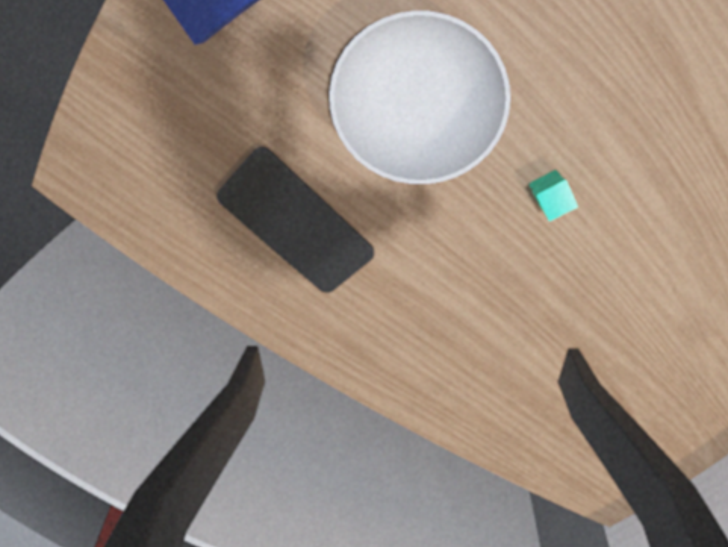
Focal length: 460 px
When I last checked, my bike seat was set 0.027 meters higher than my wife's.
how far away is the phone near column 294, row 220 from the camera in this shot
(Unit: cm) Approx. 42.7 cm.
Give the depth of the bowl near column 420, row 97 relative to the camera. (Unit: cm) Approx. 36.4 cm.
